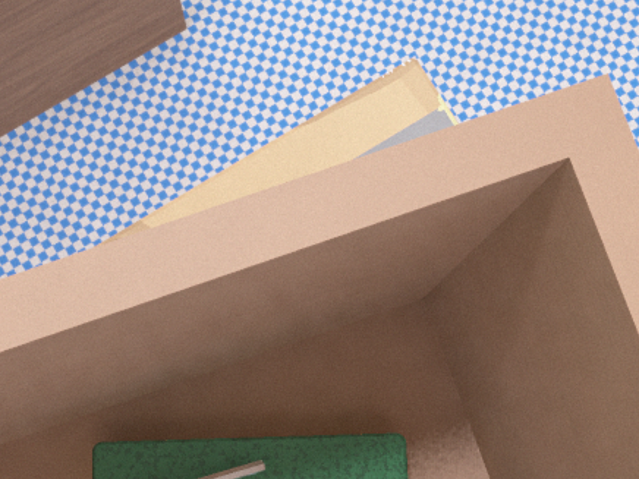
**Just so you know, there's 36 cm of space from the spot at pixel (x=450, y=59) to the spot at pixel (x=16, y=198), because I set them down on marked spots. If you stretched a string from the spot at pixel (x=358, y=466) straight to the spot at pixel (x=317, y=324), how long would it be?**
4.2 cm

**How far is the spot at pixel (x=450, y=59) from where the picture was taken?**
89.8 cm

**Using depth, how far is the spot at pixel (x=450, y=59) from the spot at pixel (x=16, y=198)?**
36 cm

